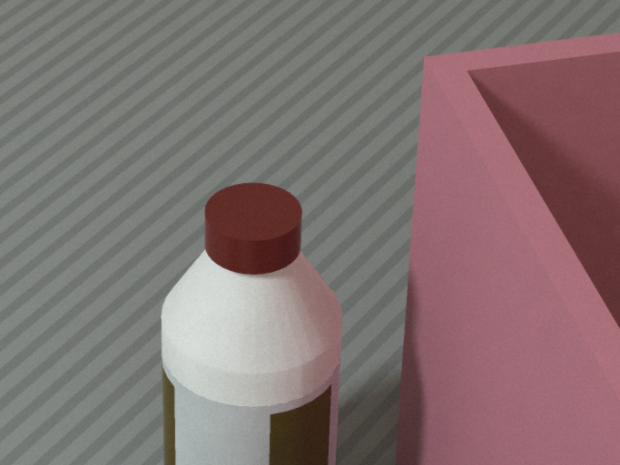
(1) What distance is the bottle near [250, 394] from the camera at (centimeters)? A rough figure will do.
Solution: Approx. 66cm.
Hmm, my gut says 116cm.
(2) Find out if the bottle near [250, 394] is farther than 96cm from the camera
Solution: No.
